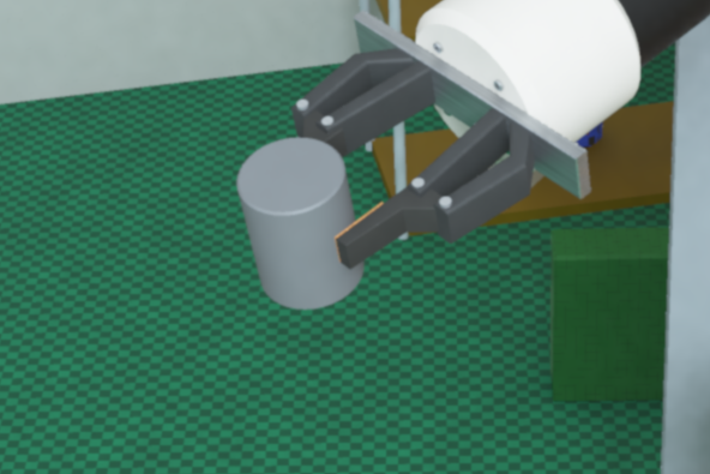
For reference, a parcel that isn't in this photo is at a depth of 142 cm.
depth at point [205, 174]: 327 cm
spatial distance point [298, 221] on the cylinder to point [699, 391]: 84 cm
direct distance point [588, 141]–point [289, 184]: 241 cm
